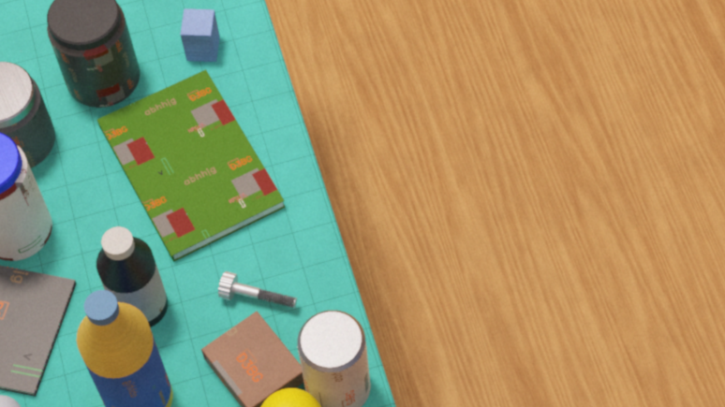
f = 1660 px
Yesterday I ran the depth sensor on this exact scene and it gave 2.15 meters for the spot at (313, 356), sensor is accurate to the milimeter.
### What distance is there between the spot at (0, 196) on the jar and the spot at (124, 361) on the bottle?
~0.32 meters

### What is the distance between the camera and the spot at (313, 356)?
2.15 meters

